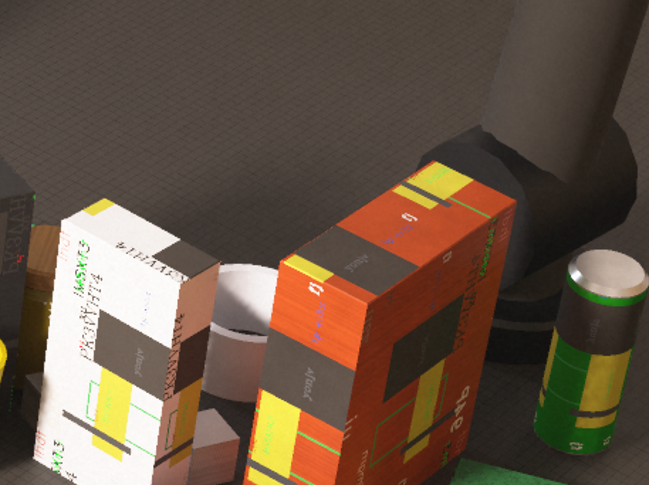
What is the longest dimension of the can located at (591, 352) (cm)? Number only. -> 14
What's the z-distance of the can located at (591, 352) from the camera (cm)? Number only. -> 215
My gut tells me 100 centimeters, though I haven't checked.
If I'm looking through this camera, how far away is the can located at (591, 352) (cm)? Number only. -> 215
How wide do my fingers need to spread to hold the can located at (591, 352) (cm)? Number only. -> 5
